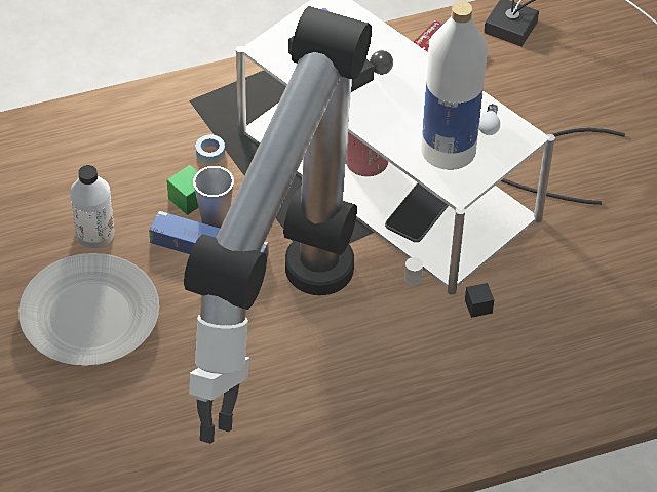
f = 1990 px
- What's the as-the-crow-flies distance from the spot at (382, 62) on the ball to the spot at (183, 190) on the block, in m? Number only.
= 0.39
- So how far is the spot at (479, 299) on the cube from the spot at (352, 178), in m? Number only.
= 0.34
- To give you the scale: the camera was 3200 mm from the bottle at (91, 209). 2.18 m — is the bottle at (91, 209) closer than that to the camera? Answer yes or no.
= No.
